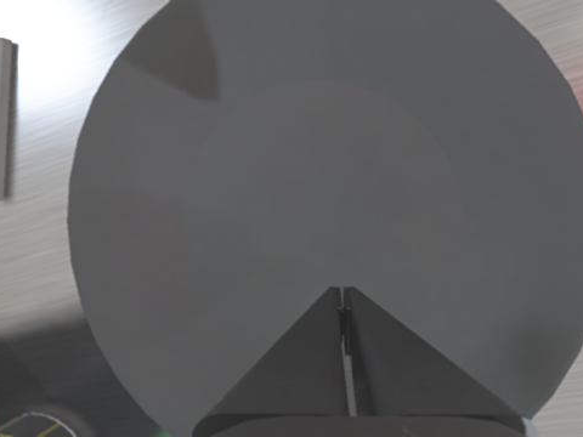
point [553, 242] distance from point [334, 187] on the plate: 9.2 centimetres
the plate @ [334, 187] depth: 23.8 centimetres
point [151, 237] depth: 26.2 centimetres
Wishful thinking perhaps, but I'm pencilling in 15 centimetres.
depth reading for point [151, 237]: 26.2 centimetres
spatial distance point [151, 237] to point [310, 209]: 8.1 centimetres
